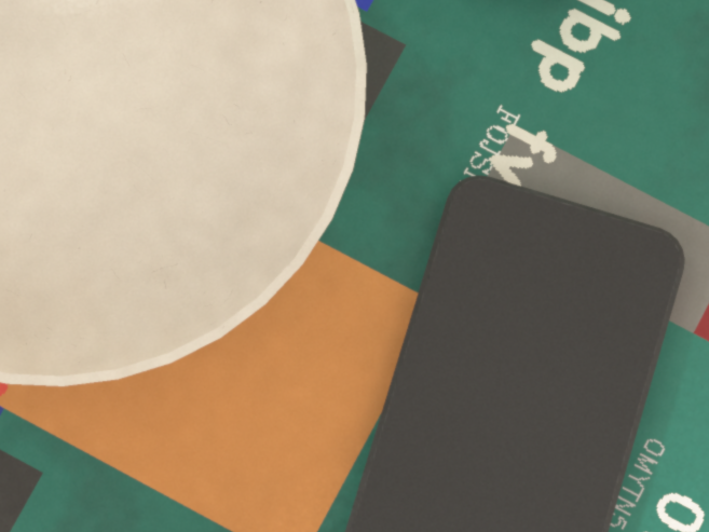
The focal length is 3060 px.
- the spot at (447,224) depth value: 966 mm
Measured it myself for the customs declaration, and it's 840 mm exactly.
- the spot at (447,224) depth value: 840 mm
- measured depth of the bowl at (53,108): 847 mm
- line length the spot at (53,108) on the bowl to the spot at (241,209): 62 mm
